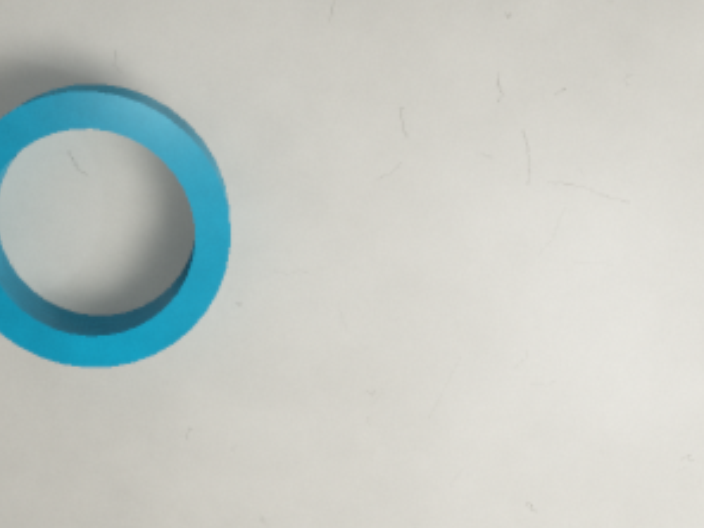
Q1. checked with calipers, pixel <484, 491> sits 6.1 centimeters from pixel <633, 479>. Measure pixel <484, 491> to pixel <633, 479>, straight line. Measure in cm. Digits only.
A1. 6.1

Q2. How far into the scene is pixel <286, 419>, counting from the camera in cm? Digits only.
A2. 40.8

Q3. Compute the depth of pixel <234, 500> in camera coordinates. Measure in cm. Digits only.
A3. 41.5

